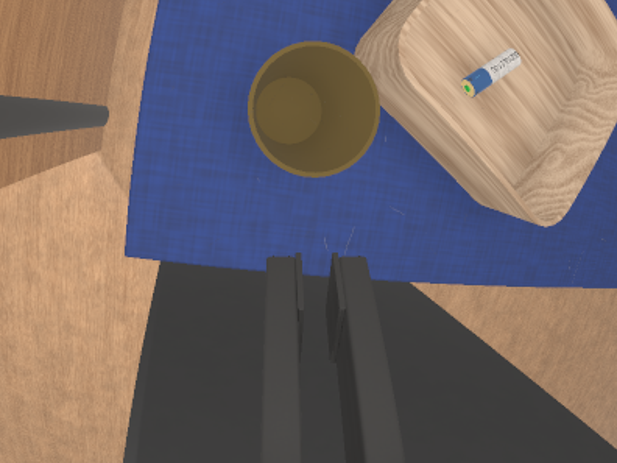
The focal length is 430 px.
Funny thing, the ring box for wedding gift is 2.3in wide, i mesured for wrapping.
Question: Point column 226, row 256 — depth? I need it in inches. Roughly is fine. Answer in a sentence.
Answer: It's roughly 13in from the lens.

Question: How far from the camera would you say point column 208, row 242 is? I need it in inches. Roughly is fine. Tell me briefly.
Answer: 13in.

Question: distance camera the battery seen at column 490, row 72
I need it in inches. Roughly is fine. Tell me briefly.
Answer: Roughly 13in from the viewpoint.

